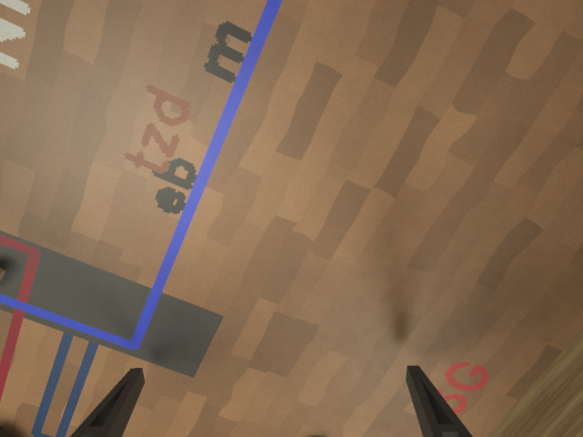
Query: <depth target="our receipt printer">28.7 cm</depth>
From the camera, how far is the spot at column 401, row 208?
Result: Along the camera's viewing axis, the spot at column 401, row 208 is 13.8 cm out.
